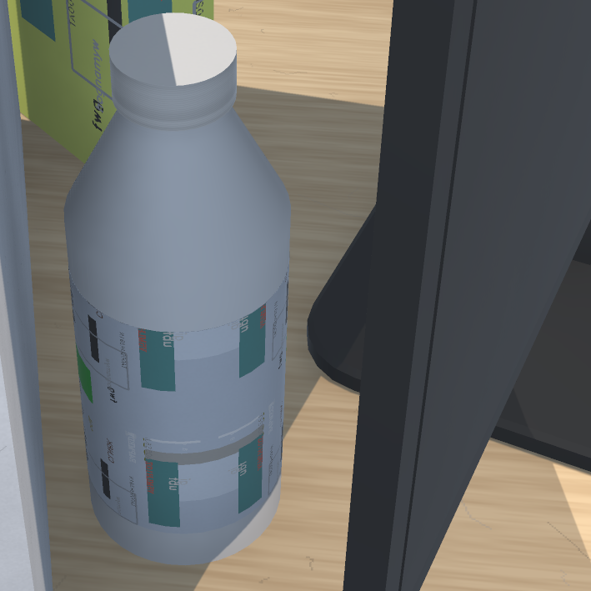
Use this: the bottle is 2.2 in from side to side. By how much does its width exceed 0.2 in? 2 in
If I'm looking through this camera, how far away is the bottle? 14.6 in
